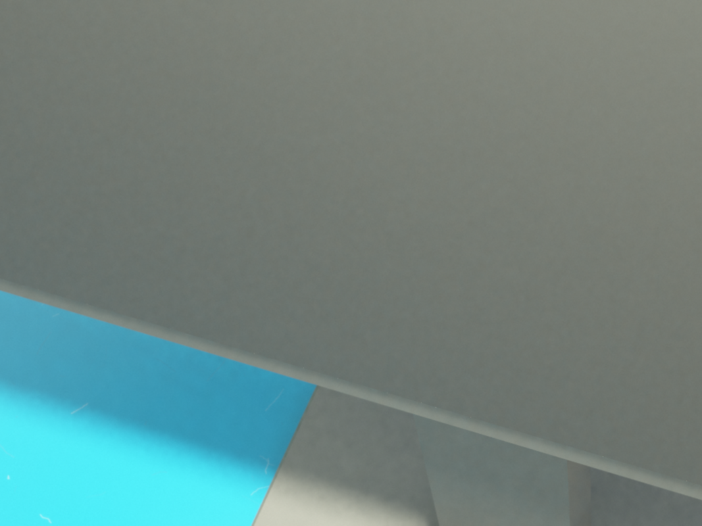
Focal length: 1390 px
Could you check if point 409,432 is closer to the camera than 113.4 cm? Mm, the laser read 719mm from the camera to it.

yes

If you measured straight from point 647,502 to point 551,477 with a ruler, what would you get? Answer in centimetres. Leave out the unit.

13.5

